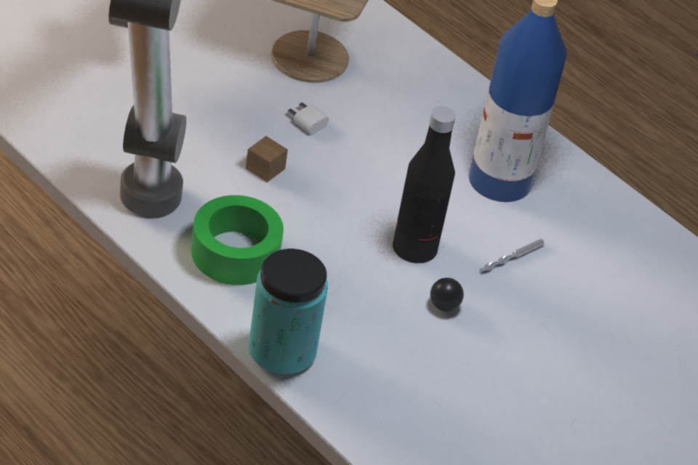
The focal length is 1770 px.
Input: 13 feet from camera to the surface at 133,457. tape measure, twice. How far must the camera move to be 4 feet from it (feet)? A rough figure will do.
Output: 9 feet.
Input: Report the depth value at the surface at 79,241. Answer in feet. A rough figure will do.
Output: 14 feet.
